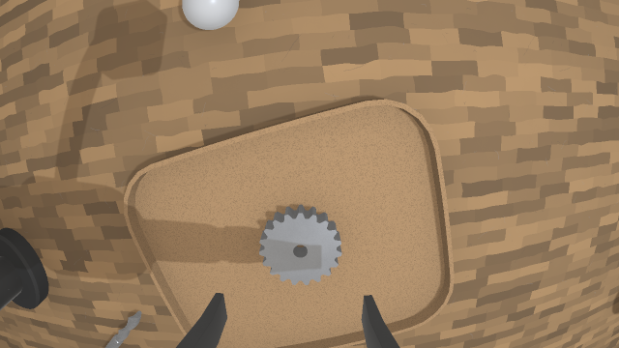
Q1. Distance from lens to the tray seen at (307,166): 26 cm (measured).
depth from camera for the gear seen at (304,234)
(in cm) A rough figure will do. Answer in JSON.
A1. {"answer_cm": 26}

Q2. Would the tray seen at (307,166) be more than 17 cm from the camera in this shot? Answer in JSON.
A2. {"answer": true}

